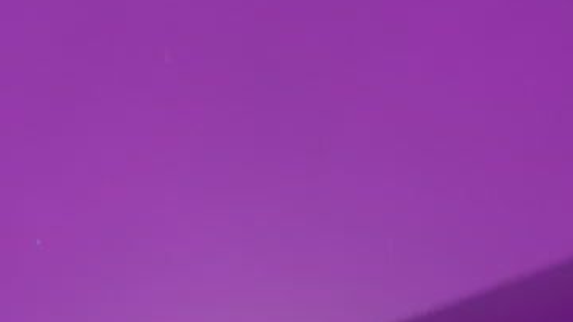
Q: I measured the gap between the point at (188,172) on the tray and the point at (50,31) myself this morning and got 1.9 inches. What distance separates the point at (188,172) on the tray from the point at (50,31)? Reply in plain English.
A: 1.9 inches
